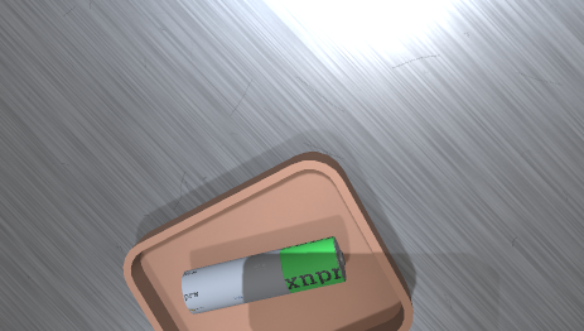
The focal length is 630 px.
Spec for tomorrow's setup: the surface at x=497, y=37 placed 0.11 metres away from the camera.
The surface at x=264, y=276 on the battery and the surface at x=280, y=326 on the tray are 0.036 metres apart.
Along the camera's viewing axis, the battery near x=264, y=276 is 0.25 metres out.
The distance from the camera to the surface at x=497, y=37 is 0.242 metres.
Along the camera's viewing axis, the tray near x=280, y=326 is 0.274 metres out.
